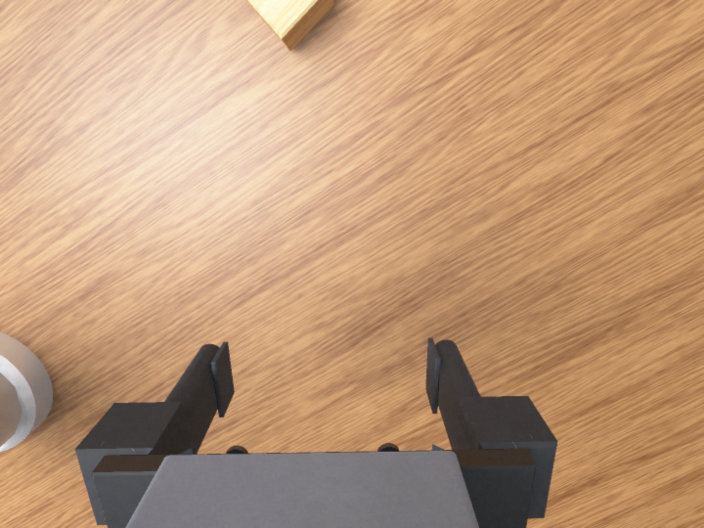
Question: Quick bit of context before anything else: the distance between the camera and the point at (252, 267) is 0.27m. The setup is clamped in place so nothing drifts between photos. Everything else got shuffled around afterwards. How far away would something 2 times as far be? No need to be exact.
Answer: That would be 0.54m.

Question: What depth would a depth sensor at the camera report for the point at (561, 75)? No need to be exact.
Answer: That's 0.24m.

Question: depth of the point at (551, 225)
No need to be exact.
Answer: That's 0.26m.

